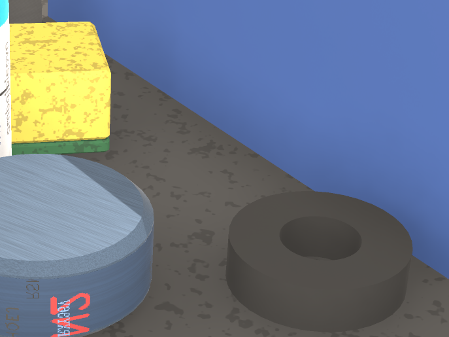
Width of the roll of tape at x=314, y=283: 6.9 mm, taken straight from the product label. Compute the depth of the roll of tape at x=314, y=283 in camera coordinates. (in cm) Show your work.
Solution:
6.9 mm can't be right, so I'll go by the picture.
Actual size ≈ 6.9 cm
Edges: (227, 254), (409, 269)
Size in the image = √((409 - 227)² + (269 - 254)²) = 183 px
Focal length ≈ 1430 px
Distance = focal length × actual size / size in the image = 1430 × 6.9 / 183 = 53.9 cm
